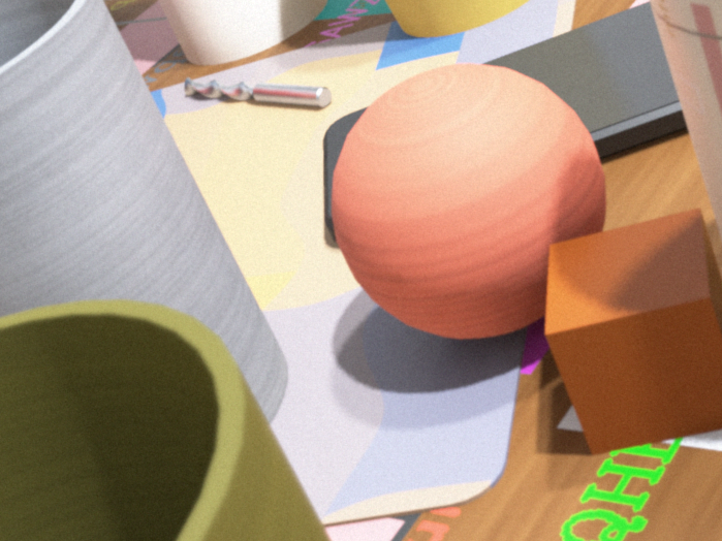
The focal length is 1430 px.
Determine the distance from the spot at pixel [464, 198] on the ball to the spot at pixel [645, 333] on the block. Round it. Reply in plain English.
In the real scene, the spot at pixel [464, 198] on the ball and the spot at pixel [645, 333] on the block are separated by 5 cm, point to point.
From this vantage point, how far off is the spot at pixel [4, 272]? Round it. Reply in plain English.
The camera sees the spot at pixel [4, 272] at a depth of 28 cm.
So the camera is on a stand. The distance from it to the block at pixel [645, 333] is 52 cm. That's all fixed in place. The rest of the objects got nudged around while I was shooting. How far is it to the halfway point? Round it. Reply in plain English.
That comes to 26 cm.
